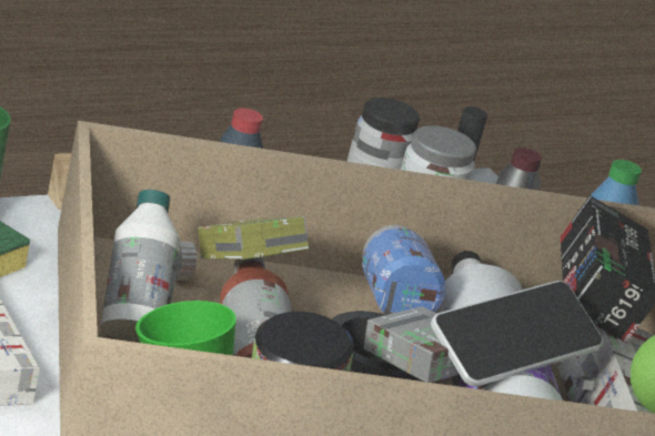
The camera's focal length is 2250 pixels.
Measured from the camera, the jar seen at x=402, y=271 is 205 centimeters away.
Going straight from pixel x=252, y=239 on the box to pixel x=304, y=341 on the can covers 16 centimeters.
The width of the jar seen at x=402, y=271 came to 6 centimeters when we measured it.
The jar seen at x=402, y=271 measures 6 centimeters across.
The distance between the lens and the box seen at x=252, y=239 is 196 centimeters.
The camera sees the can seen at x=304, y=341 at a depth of 183 centimeters.
